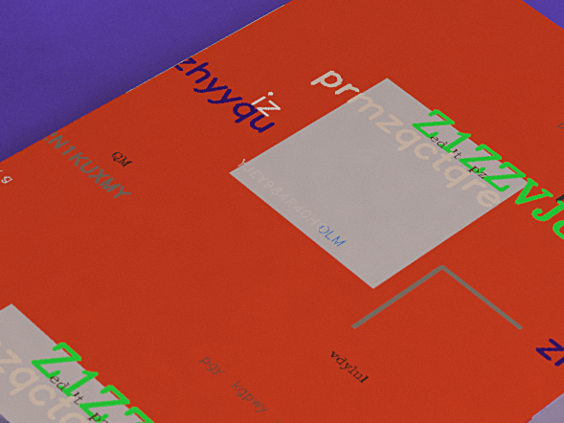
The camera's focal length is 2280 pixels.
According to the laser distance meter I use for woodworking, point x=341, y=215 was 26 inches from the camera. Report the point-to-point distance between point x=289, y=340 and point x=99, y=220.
A straight line from point x=289, y=340 to point x=99, y=220 would be 2.7 inches long.

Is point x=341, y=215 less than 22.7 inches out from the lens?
no

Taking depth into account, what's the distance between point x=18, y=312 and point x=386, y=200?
A string stretched from point x=18, y=312 to point x=386, y=200 would measure 4.6 inches.

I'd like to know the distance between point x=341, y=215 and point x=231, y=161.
Going straight from point x=341, y=215 to point x=231, y=161 covers 1.5 inches.

